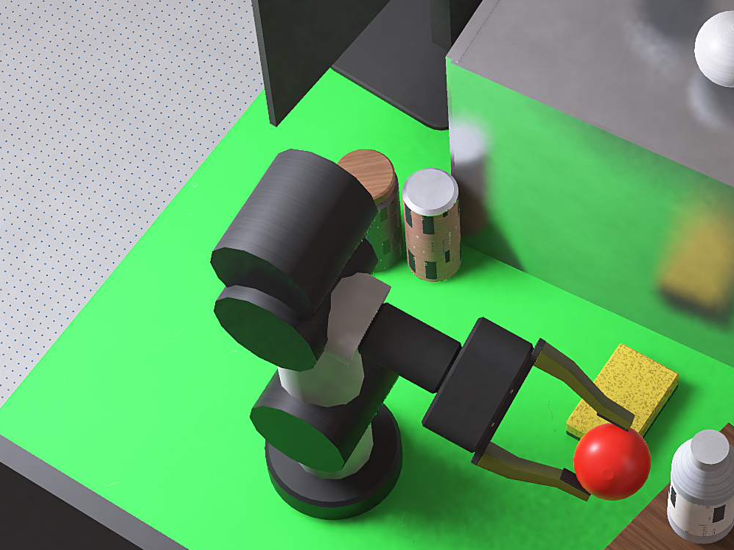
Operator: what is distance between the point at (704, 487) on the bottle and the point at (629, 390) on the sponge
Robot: Approximately 0.46 m.
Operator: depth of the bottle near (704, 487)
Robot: Somewhere near 2.16 m.
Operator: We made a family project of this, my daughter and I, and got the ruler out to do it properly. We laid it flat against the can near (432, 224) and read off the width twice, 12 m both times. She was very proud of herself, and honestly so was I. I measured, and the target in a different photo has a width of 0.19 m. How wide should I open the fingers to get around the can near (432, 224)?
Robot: I think there's been a mix-up: it looks like 0.05 m, not 12 m.
